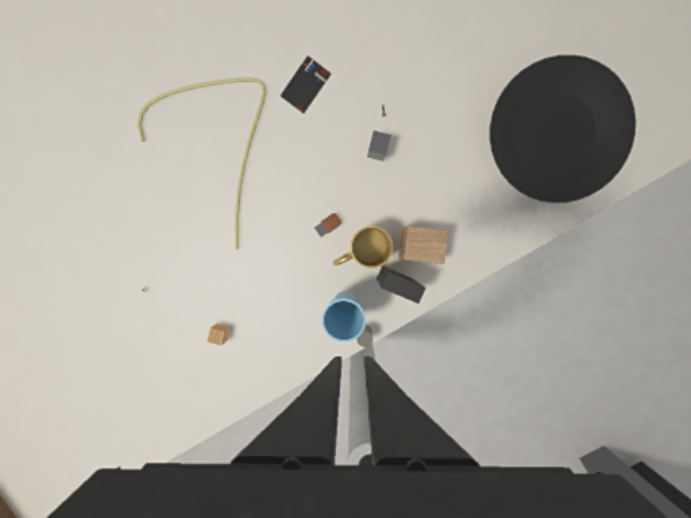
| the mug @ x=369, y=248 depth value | 53.1 centimeters |
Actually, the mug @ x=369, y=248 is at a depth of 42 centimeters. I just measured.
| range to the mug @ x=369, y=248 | 42 centimeters |
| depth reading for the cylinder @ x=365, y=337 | 40.1 centimeters |
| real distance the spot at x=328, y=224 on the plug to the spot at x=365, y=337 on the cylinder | 16.8 centimeters |
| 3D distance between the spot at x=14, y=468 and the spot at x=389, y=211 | 73.1 centimeters |
